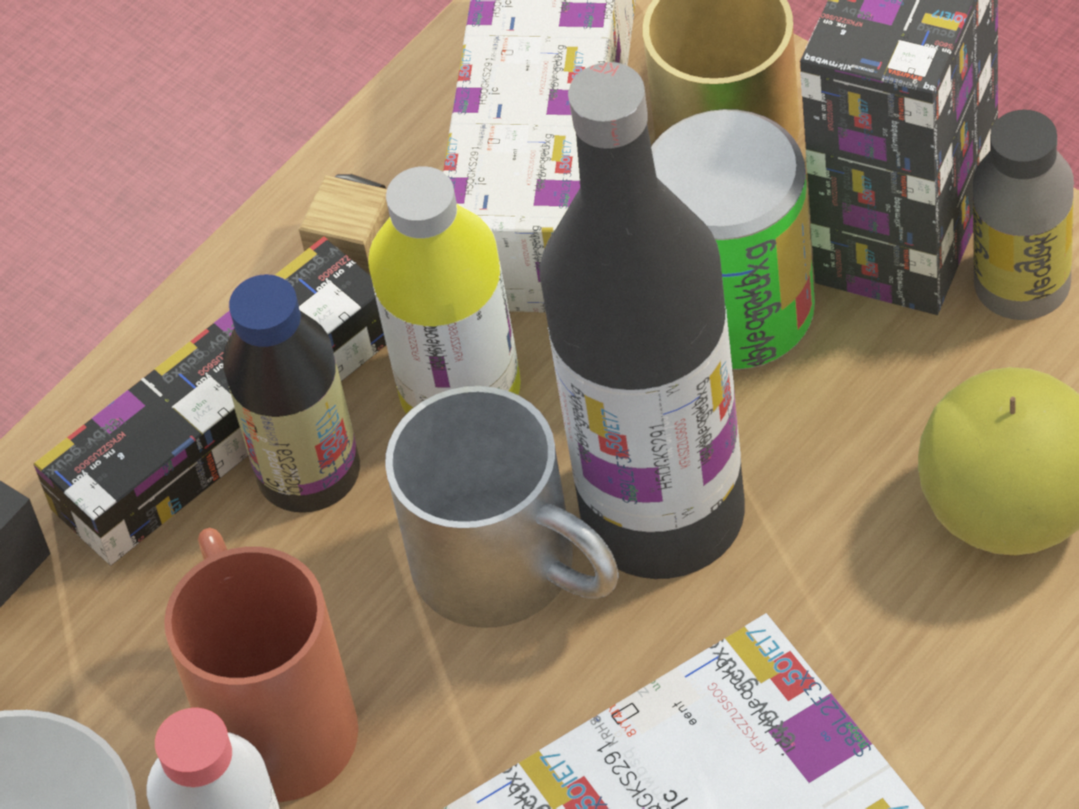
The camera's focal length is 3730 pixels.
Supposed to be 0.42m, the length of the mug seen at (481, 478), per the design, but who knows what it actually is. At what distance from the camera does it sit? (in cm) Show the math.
Actual span: about 10.9 cm
Opposite edges: (459, 388), (527, 617)
Apparent span = sqrt((527 - 459)^2 + (617 - 388)^2) = 239 px
Distance = focal length * actual span / apparent span = 3730 * 10.9 / 239 = 170.1 cm
